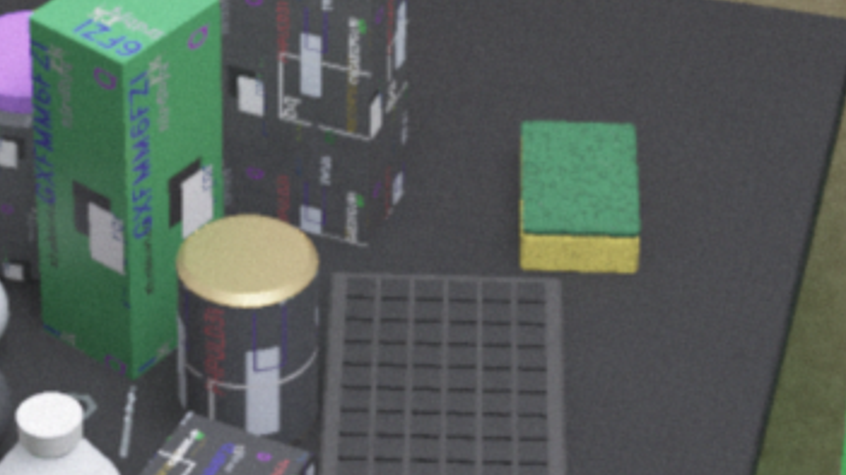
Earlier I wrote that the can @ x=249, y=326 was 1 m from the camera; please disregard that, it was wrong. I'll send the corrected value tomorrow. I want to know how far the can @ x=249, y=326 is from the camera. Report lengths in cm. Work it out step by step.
True size ≈ 11.2 cm
Edge pixels: (247, 218), (247, 430)
Size in pixels = 430 − 218 = 212 px
Focal length ≈ 3570 px
Distance from the camera = focal length × true size / size in pixels = 3570 × 11.2 / 212 = 188.6 cm
